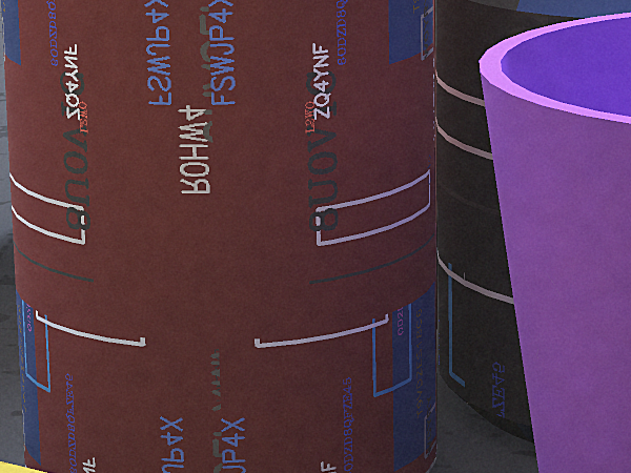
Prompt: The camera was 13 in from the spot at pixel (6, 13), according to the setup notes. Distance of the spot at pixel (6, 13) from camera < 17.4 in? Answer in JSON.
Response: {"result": true}

